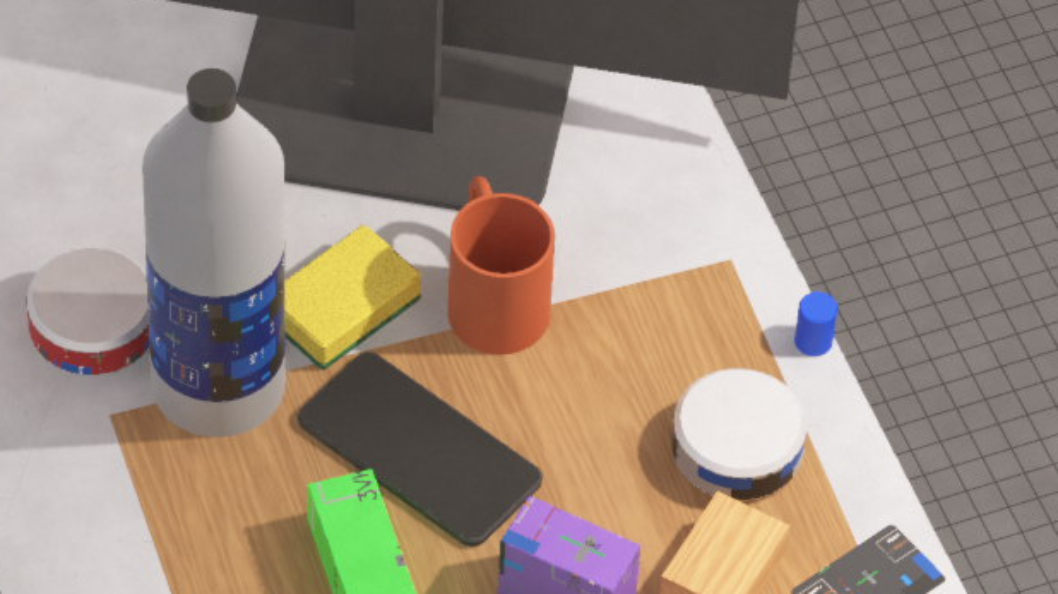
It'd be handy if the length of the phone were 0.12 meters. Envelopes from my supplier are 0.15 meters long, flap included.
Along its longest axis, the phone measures 0.15 meters.
